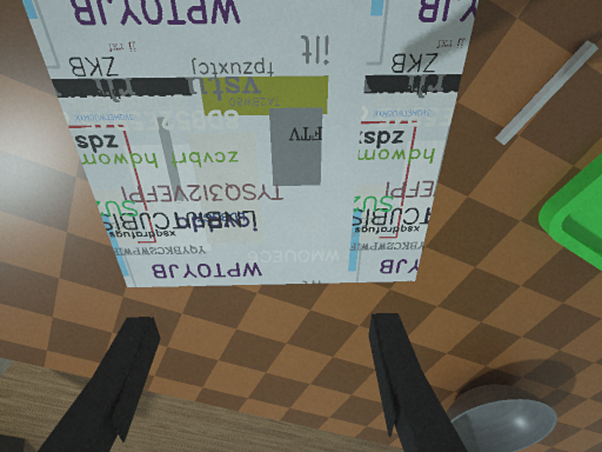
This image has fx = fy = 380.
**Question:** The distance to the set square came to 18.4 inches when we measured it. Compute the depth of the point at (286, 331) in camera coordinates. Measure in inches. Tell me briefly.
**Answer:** About 12.1 inches.

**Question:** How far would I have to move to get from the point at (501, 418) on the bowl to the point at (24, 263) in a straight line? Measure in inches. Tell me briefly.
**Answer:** I'd say 17.4 inches.

